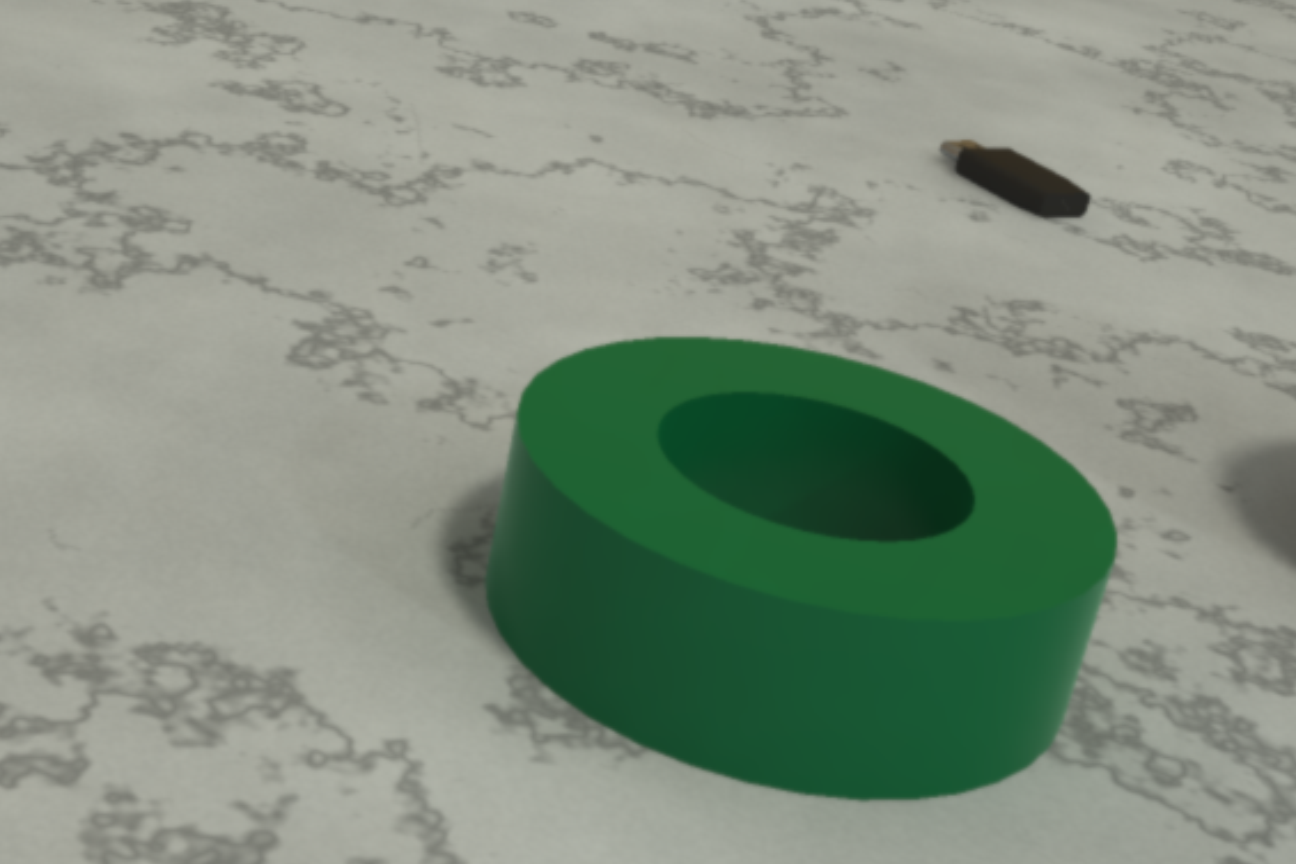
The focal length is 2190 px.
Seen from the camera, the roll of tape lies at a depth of 18.9 centimeters.
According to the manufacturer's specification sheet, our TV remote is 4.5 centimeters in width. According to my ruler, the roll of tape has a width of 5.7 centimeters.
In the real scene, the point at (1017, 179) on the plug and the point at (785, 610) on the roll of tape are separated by 20.1 centimeters, point to point.
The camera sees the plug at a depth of 37.3 centimeters.
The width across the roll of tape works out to 5.7 centimeters.
